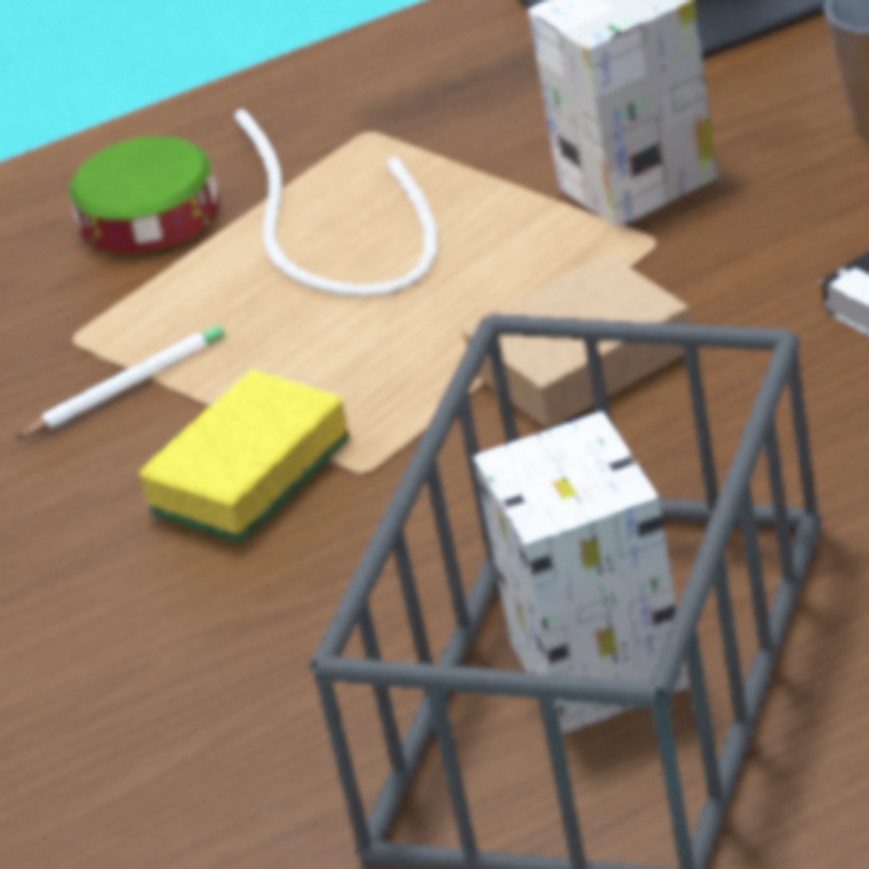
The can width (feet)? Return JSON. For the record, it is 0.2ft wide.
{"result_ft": 0.2}
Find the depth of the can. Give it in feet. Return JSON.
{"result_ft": 4.9}
